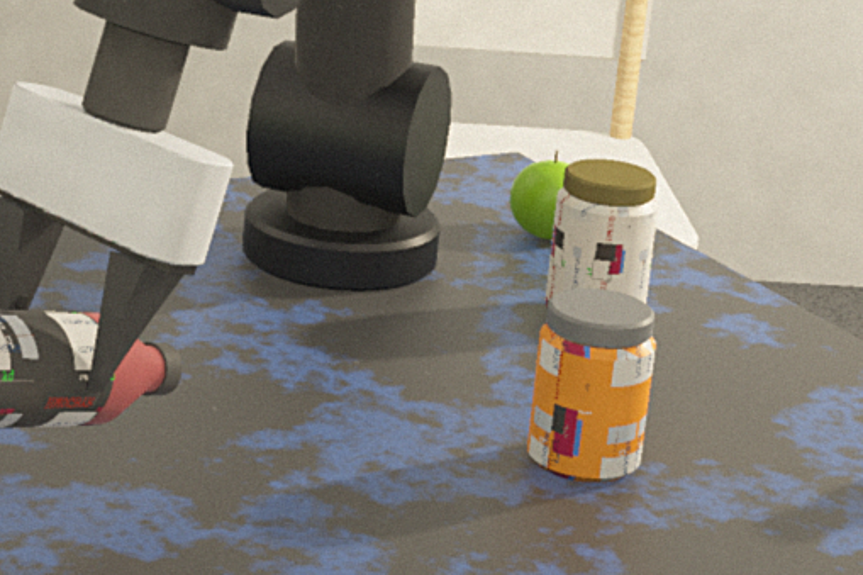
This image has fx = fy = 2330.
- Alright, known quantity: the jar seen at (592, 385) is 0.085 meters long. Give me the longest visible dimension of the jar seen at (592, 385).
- 0.085 meters
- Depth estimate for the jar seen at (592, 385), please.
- 1.015 meters
